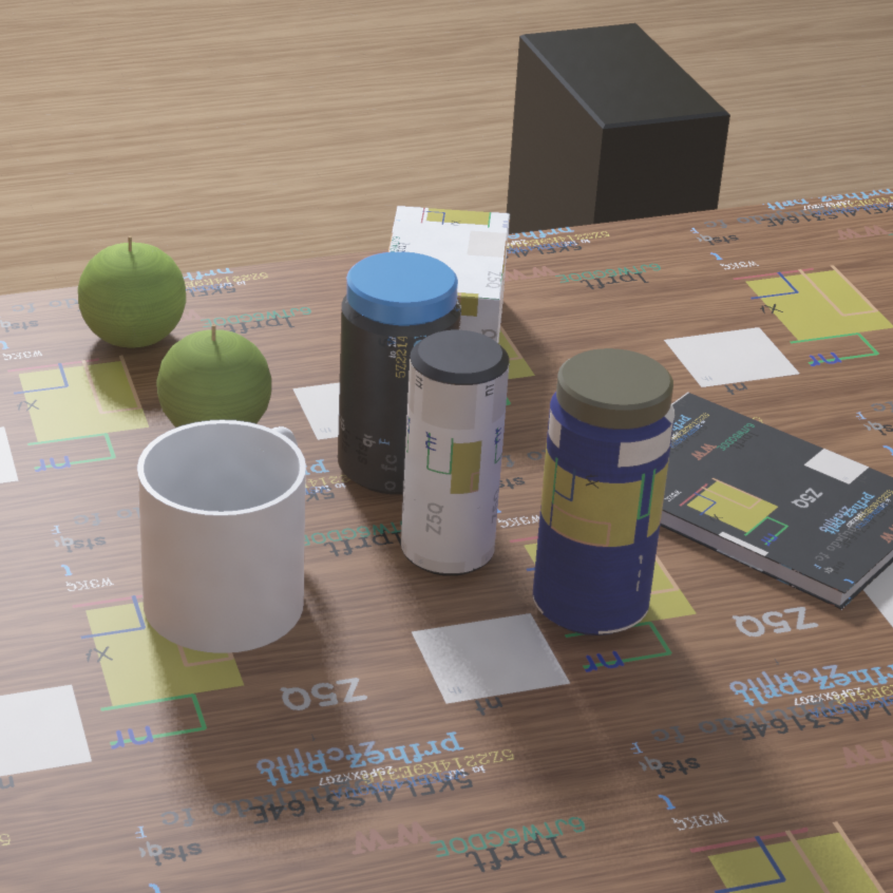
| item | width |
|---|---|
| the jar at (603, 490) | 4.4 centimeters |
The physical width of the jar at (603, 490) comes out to 4.4 centimeters.
